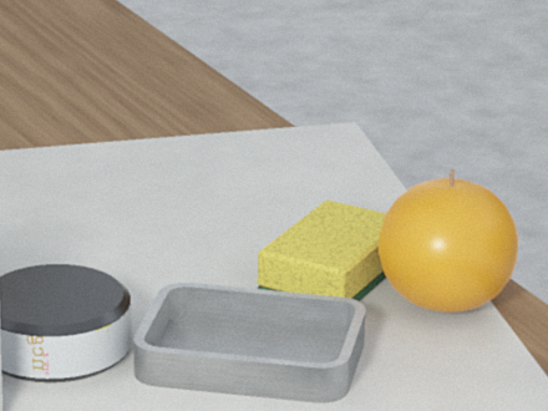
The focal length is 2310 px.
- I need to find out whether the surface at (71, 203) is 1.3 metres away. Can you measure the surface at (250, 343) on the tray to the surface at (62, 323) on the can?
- It's about 0.11 metres.
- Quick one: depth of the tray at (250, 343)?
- 1.3 metres from the camera.
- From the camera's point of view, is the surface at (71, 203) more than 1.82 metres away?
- No.
